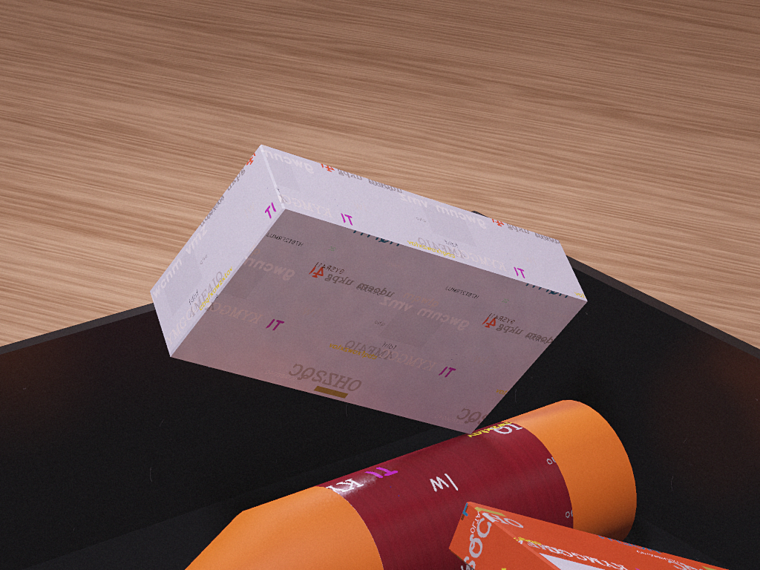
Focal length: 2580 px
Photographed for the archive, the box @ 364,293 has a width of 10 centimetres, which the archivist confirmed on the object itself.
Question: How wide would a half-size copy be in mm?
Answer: 50

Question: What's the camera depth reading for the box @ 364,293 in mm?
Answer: 1105

